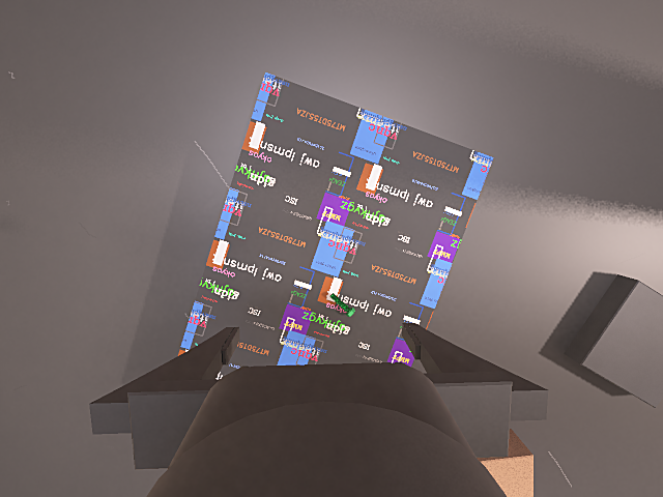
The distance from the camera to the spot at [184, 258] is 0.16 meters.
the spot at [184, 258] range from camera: 0.16 meters.
